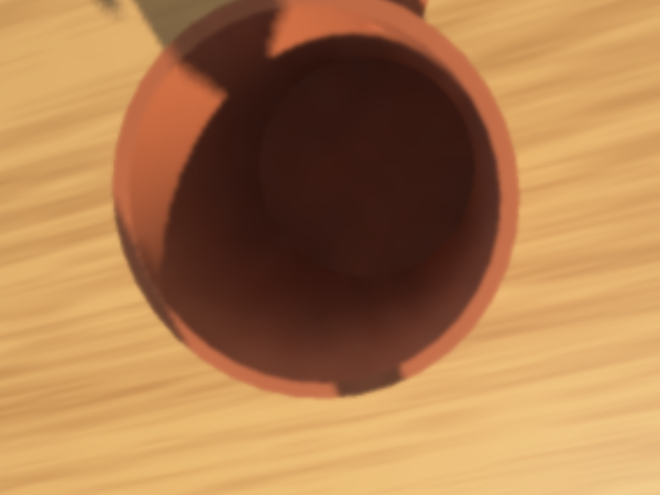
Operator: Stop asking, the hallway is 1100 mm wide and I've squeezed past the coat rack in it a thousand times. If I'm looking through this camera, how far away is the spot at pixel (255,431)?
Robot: 228 mm
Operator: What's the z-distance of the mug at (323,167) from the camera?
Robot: 205 mm
